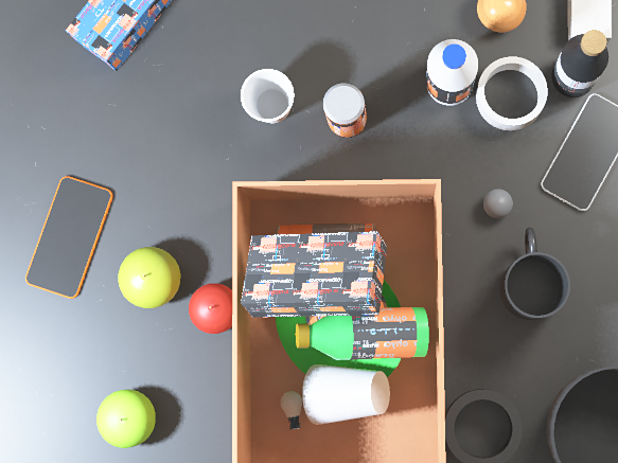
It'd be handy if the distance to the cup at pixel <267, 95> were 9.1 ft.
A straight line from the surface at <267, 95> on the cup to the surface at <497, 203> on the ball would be 1.1 ft long.
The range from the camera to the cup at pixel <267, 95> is 6.8 ft.
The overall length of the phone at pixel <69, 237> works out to 0.5 ft.
